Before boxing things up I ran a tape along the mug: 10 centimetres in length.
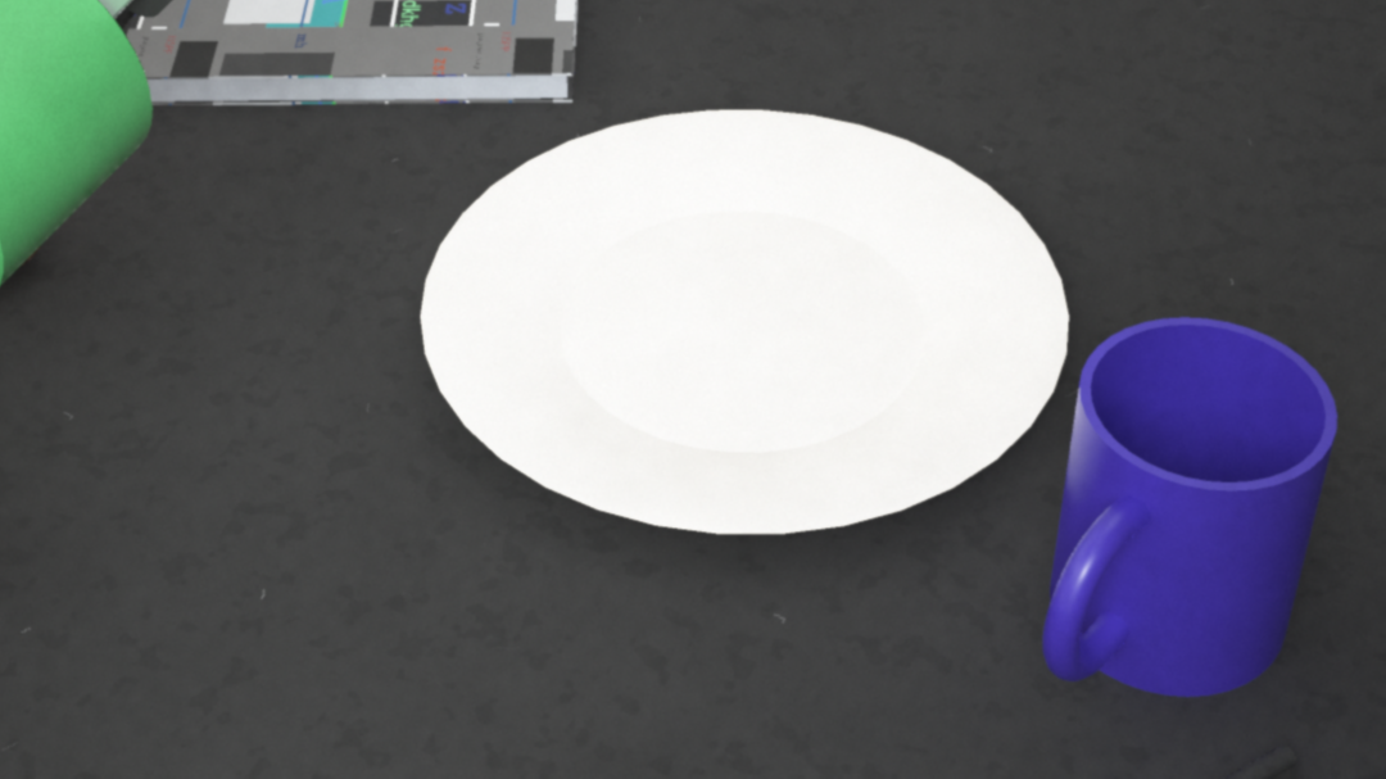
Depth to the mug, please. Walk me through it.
Actual span ≈ 10.0 cm (from the question)
Edges: (1165, 695), (1220, 321)
Apparent span = √((1220 - 1165)² + (695 - 321)²) = 378 px
Focal length ≈ 2220 px
Depth = focal length · actual span / apparent span = 2220 · 10.0 / 378 = 58.7 cm
